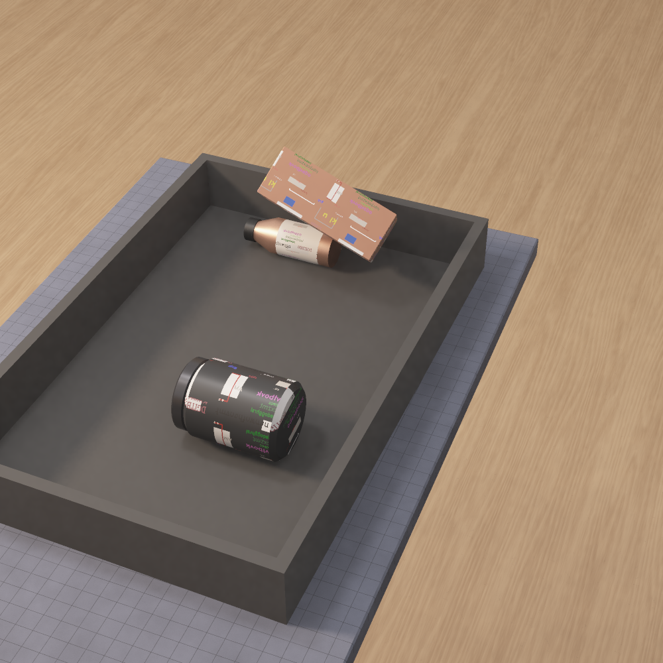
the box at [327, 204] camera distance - 4.7 feet
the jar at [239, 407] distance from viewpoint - 4.1 feet
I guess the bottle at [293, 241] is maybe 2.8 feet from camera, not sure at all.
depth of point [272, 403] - 4 feet
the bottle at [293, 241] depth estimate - 5 feet
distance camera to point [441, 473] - 8.3 feet
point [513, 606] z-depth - 7.4 feet
